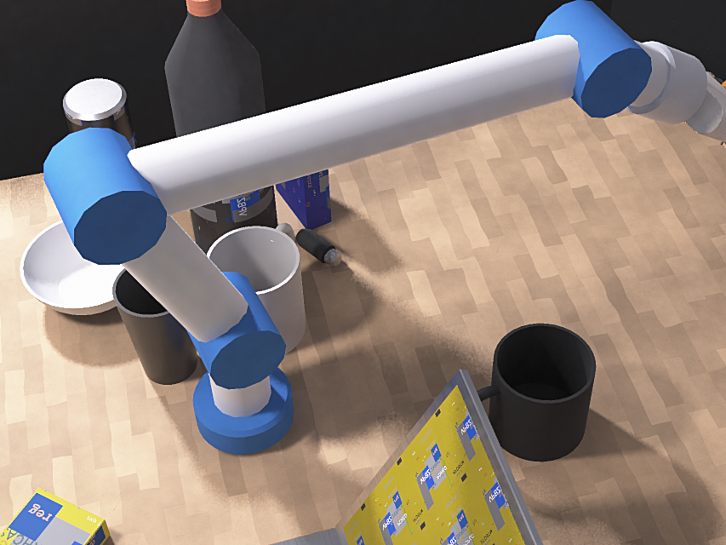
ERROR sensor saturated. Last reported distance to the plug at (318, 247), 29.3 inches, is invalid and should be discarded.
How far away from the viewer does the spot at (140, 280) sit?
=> ~37.8 inches.
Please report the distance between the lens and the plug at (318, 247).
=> ~50.4 inches.
